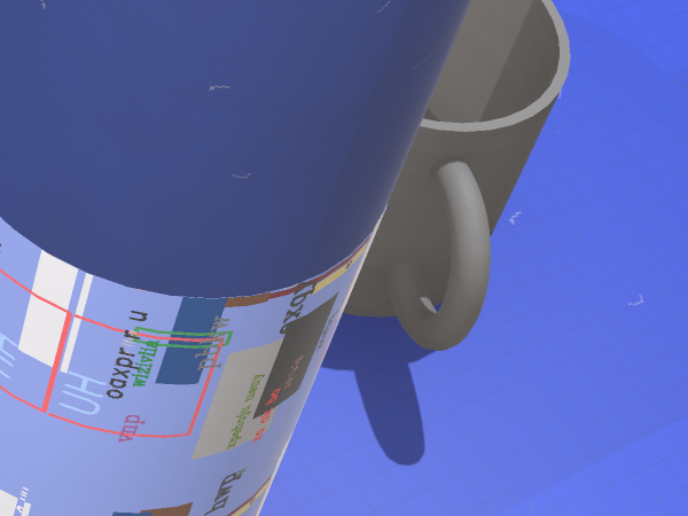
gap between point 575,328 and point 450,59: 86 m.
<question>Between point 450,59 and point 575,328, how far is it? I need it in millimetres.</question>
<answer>It looks closer to 86 millimetres, so I'd double-check that 86 m.</answer>
